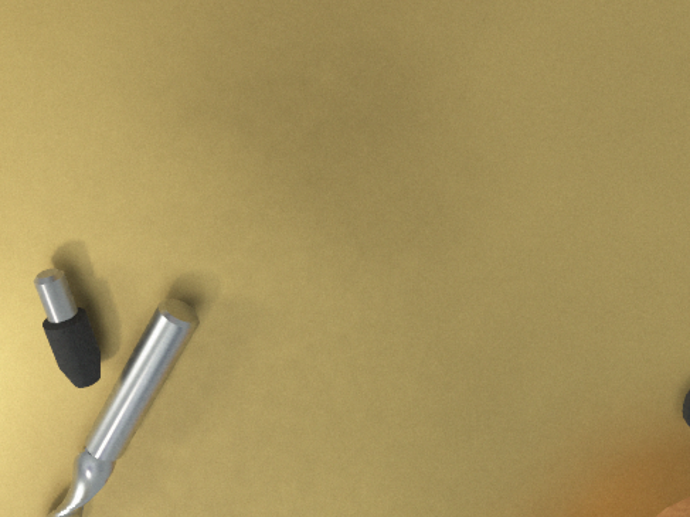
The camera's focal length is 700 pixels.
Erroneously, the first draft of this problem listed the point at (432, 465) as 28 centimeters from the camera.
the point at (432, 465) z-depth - 23 centimeters
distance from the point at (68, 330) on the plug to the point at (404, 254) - 9 centimeters
